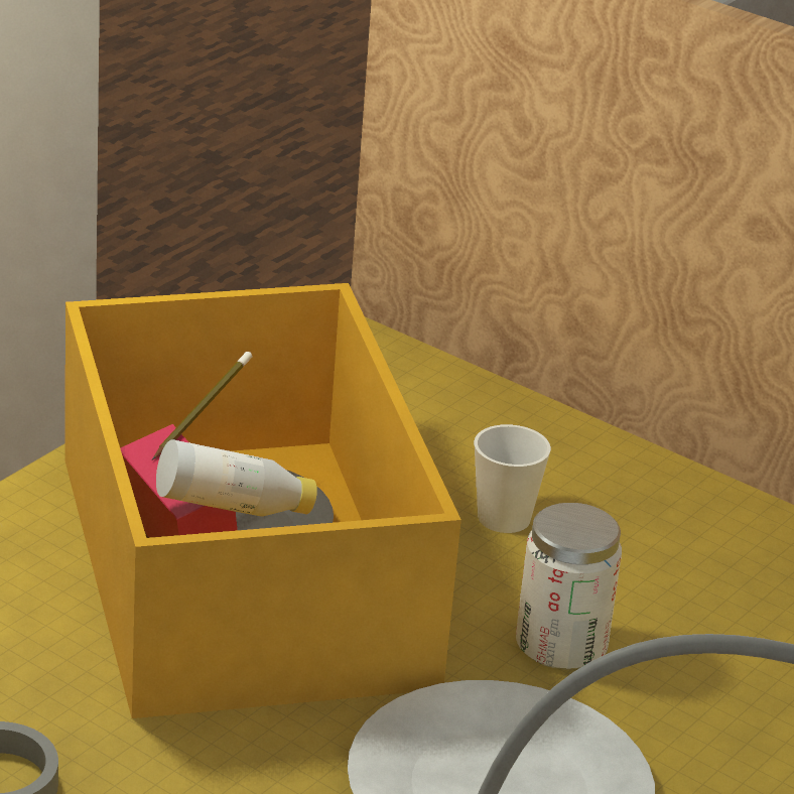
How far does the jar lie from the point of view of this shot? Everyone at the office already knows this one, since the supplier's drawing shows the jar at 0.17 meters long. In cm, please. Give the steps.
Actual size ≈ 17.0 cm (given)
Edge pixels: (557, 668), (580, 504)
Size in pixels = √((580 - 557)² + (668 - 504)²) = 166 px
Focal length ≈ 2570 px
Distance = focal length · actual size / size in pixels = 2570 · 17.0 / 166 = 263.2 cm
